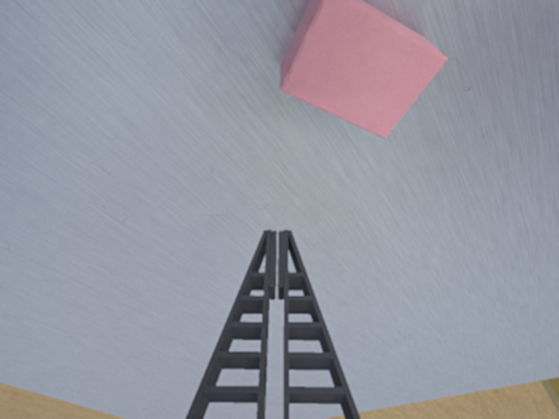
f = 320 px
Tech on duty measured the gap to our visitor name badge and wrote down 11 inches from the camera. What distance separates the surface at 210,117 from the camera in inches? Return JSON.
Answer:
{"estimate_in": 7.7}
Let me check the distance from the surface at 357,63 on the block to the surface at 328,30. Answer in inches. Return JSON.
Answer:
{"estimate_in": 0.8}
